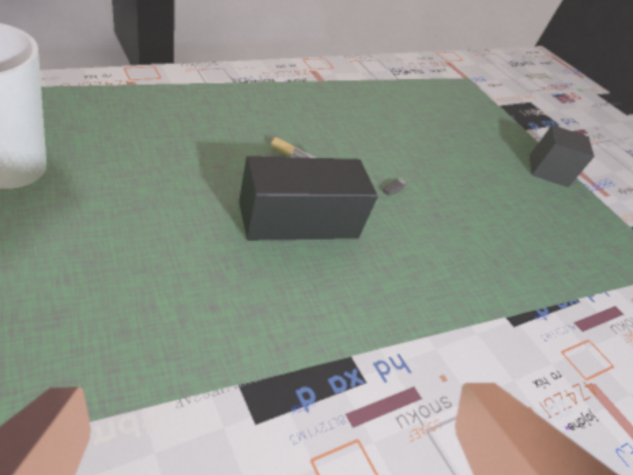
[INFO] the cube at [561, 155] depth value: 494 mm
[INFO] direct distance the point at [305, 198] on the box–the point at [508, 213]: 222 mm
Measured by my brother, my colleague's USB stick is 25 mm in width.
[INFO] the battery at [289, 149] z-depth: 430 mm
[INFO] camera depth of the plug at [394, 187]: 433 mm
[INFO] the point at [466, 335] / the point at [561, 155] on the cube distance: 251 mm
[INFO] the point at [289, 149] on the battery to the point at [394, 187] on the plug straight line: 100 mm
